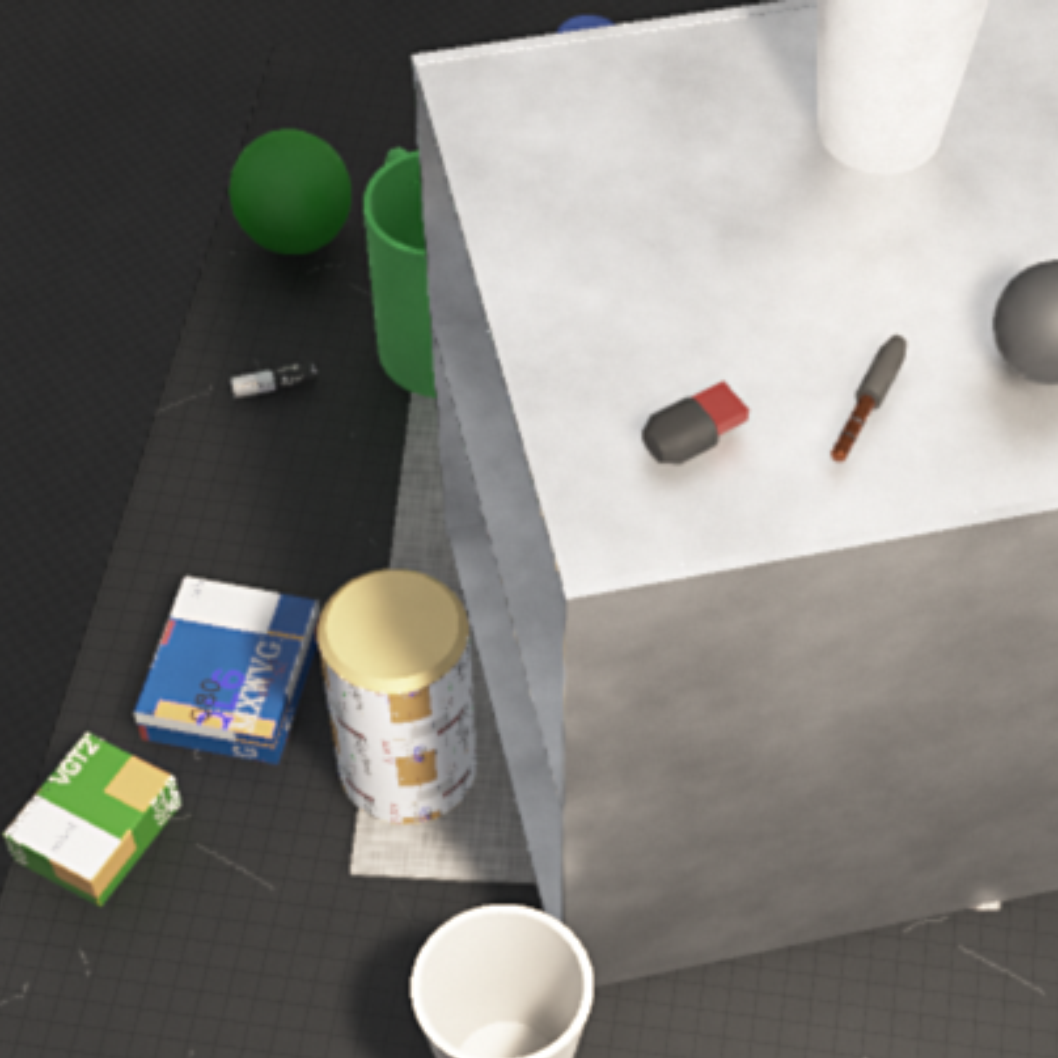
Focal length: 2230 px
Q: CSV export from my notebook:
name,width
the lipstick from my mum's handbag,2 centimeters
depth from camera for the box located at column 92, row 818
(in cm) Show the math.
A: True size ≈ 5.5 cm
Endpoints: (47, 782), (140, 855)
Apparent size = sqrt((140 - 47)^2 + (855 - 782)^2) = 118 px
Depth = focal length * true size / apparent size = 2230 * 5.5 / 118 = 103.9 cm
